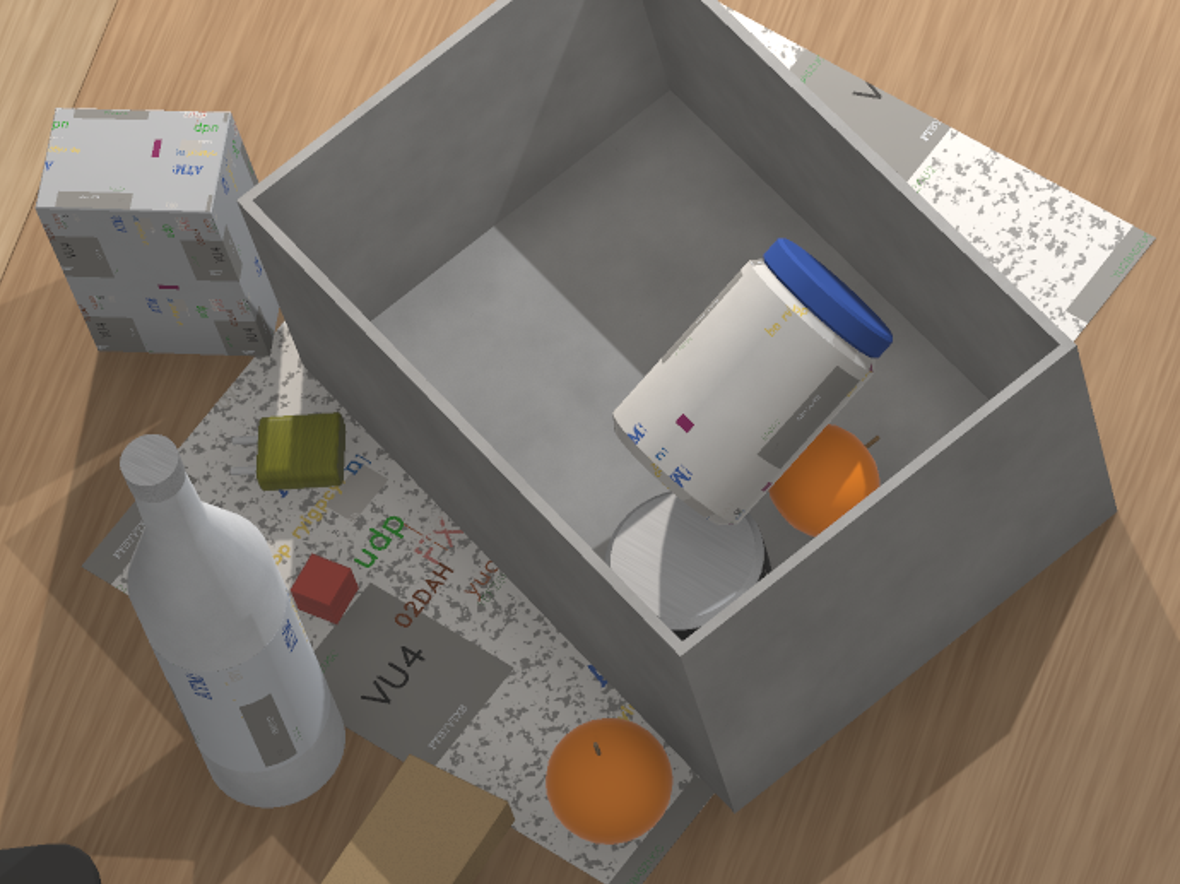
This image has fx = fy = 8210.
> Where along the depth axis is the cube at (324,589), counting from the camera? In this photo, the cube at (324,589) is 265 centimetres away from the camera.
265 centimetres
